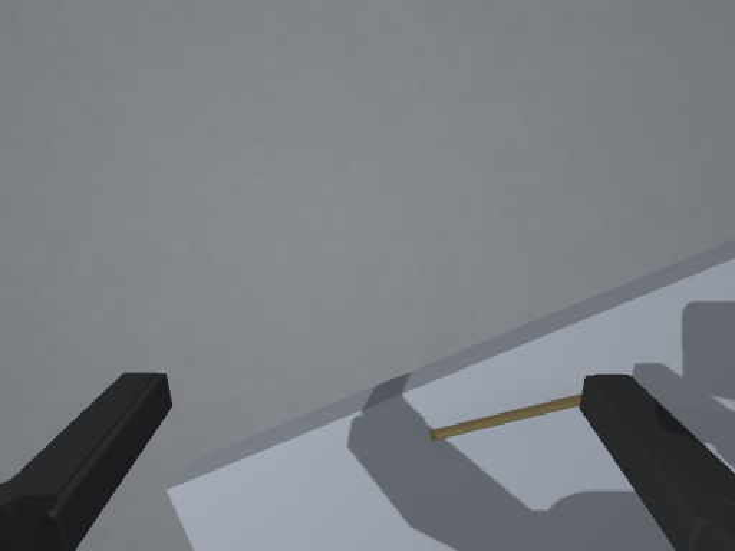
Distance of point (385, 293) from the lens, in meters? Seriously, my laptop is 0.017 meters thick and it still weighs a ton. 1.126 m.
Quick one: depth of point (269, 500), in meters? 0.189 m.
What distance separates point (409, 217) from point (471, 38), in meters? 0.462 m.
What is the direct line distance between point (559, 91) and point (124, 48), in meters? 1.082 m.
